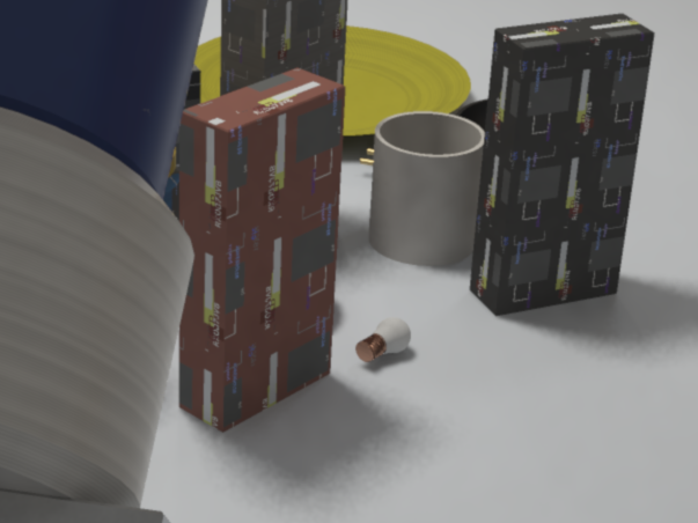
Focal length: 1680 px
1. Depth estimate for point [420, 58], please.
57 inches
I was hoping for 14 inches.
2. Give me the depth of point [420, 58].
57 inches
